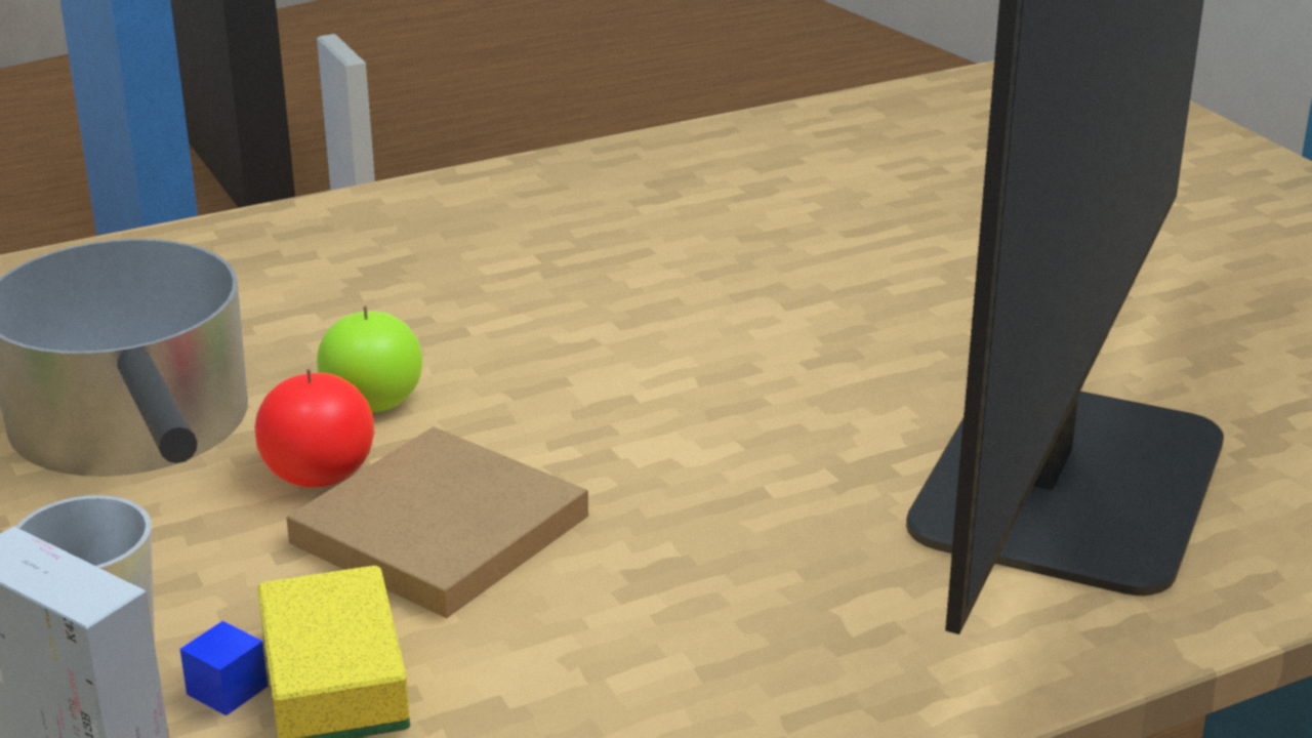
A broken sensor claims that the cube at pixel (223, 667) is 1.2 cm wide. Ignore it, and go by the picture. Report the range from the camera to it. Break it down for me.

Physical size ≈ 5.2 cm
Edge pixels: (187, 692), (263, 642)
Size in pixels = √((263 - 187)² + (692 - 642)²) = 91 px
Focal length ≈ 1970 px
Distance from the camera = focal length · physical size / size in pixels = 1970 · 5.2 / 91 = 112.6 cm
